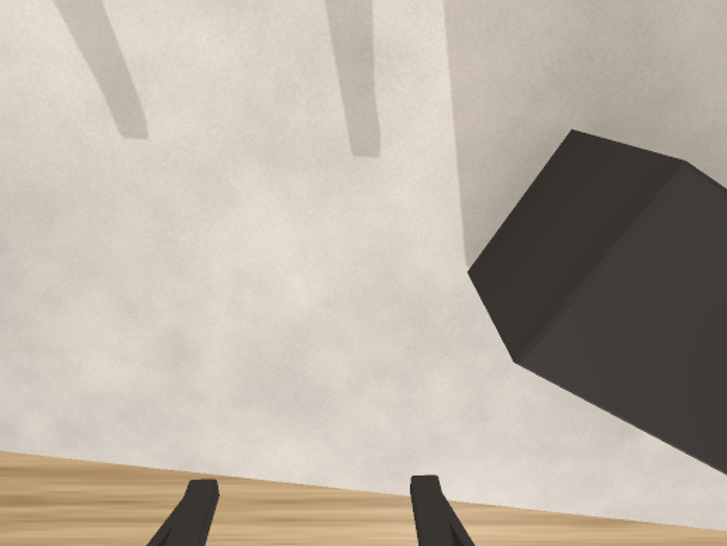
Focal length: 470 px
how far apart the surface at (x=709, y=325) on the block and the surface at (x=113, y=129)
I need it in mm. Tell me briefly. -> Straight line: 167 mm.
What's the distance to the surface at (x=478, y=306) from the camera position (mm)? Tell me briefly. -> Depth: 167 mm.
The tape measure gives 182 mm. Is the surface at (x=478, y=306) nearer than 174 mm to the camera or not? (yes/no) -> no
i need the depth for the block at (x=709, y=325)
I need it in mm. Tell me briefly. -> 115 mm.
